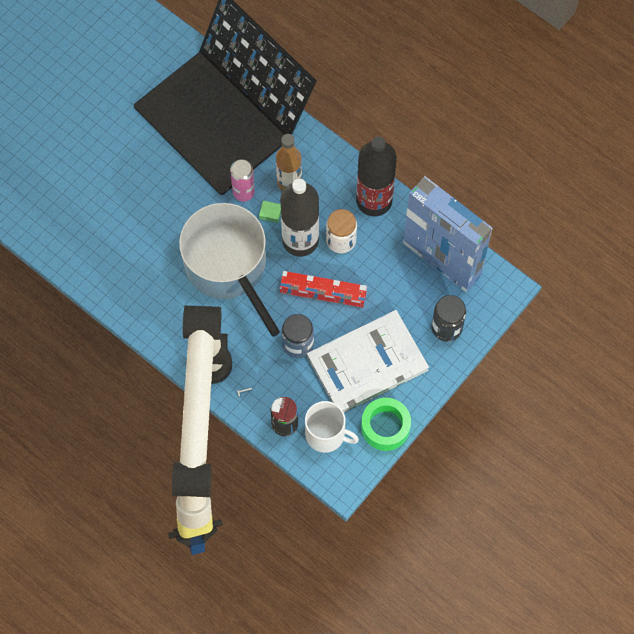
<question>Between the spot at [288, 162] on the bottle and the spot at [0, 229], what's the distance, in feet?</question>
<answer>2.4 ft.</answer>
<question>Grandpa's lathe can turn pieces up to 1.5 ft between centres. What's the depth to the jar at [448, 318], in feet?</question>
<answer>12.8 ft.</answer>
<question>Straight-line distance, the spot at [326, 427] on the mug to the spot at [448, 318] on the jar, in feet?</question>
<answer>1.2 ft.</answer>
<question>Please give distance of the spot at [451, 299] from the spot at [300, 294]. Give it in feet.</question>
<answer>1.2 ft.</answer>
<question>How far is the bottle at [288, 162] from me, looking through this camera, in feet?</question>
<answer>13.2 ft.</answer>
